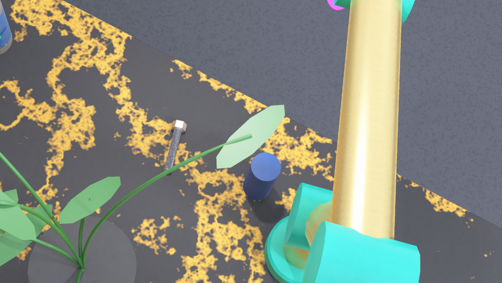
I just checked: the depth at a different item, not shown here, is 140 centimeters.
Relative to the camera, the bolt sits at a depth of 108.7 centimeters.
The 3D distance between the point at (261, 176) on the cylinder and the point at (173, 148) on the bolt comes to 15.4 centimeters.
